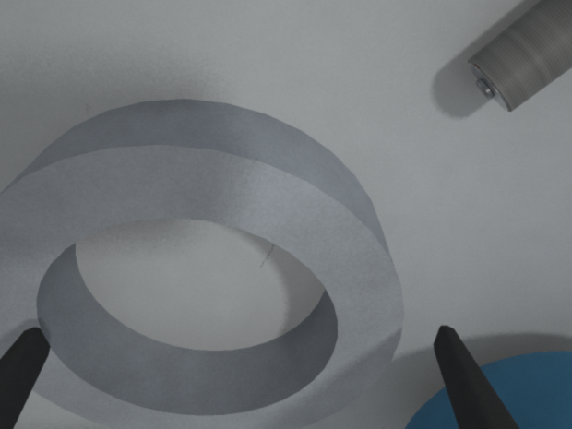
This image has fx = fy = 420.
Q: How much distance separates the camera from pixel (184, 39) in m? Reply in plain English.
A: Close to 0.089 m.
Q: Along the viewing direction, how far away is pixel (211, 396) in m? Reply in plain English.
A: 0.136 m, roughly.
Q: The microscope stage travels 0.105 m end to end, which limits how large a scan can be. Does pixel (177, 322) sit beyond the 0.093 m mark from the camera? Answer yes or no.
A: Yes.
